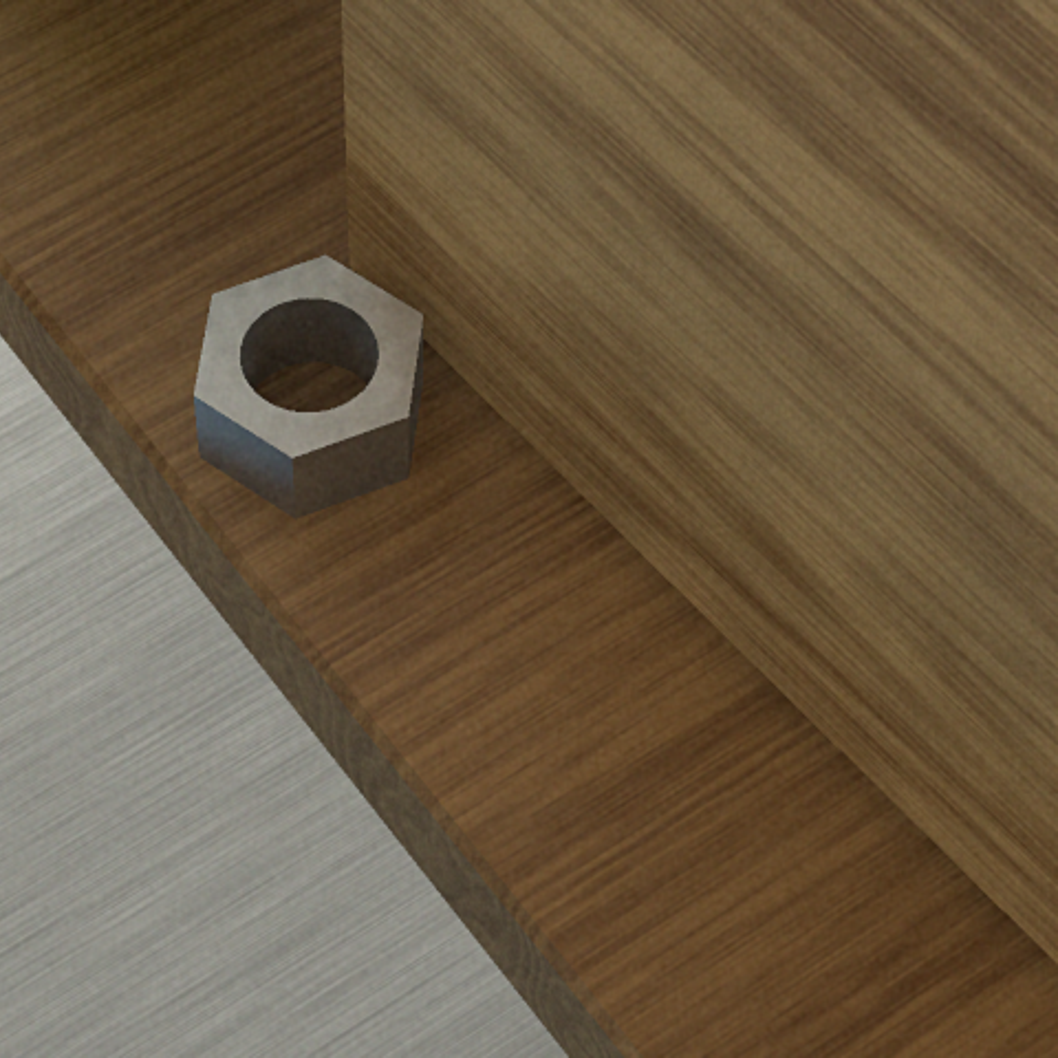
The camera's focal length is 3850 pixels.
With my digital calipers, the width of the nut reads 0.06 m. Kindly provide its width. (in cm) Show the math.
Real size = 6.0 cm (your figure)
No estimate is needed, so the answer is 6.0 cm.
